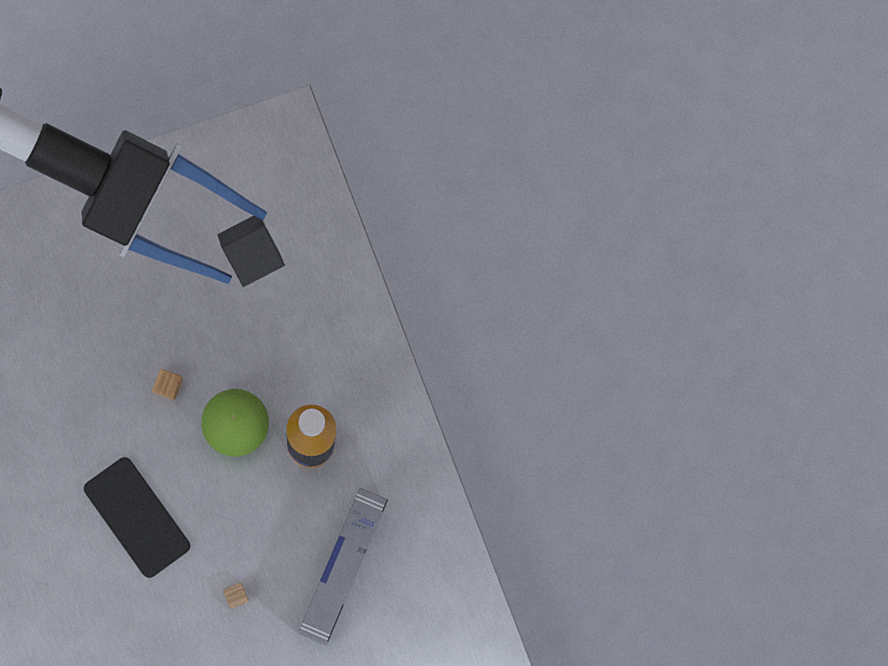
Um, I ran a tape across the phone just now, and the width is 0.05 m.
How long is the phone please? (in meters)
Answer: 0.1 m end to end.
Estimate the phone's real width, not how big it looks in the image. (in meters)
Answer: 0.05 m
